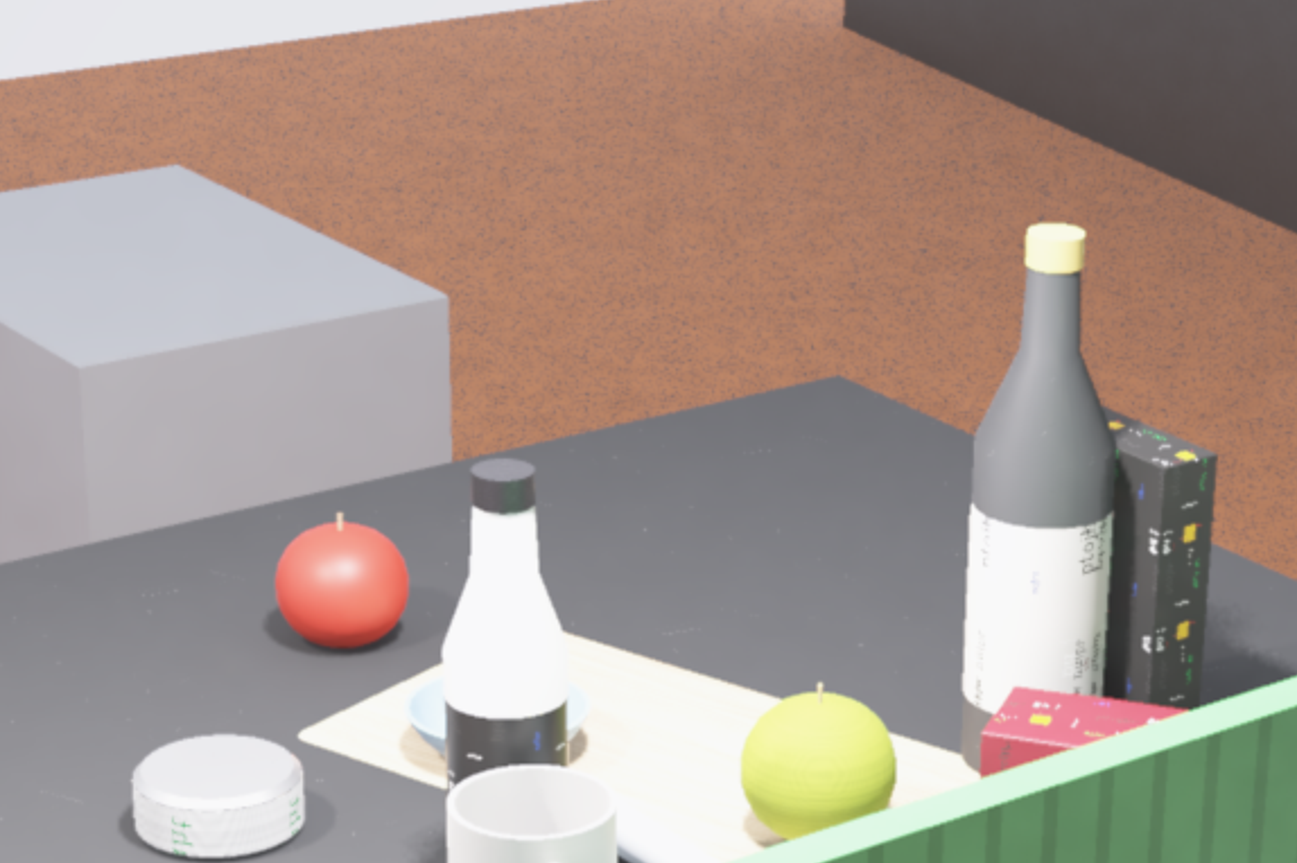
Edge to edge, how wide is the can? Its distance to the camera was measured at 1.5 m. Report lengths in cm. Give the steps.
Distance from the camera ≈ 150.0 cm (as stated)
Opposite edges: (134, 798), (301, 798)
Span in pixels = 301 − 134 = 167 px
Focal length ≈ 3560 px
Physical span = distance from the camera × span in pixels / focal length = 150.0 × 167 / 3560 = 7.0 cm
